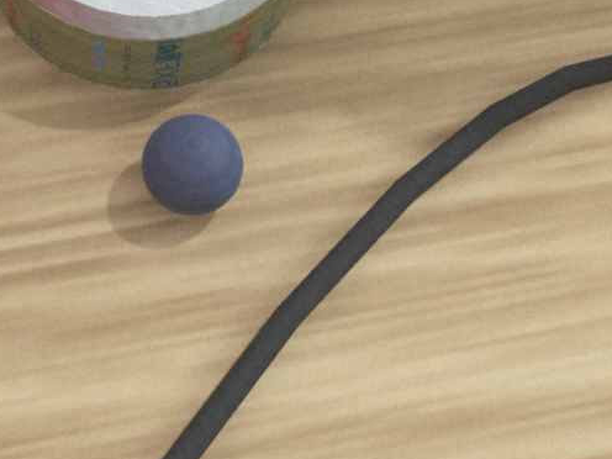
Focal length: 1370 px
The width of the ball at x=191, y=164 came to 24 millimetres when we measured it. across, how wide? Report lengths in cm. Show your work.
Real span ≈ 2.4 cm (your figure)
So the width is 2.4 cm.
